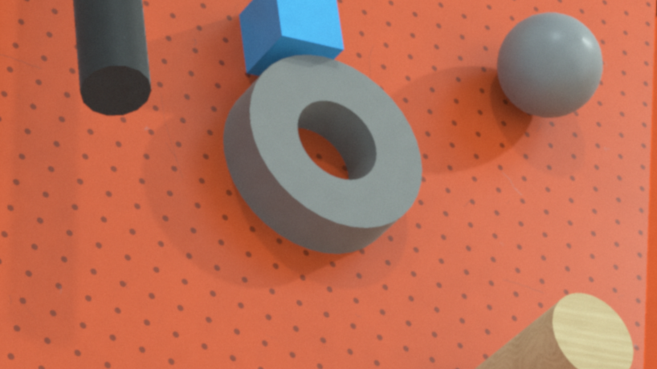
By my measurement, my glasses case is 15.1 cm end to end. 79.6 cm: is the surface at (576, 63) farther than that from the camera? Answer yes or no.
yes
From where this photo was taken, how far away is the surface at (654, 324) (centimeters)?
217 cm
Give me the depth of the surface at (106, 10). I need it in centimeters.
80.8 cm
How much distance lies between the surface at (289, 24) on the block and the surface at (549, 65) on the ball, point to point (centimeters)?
10.8 cm
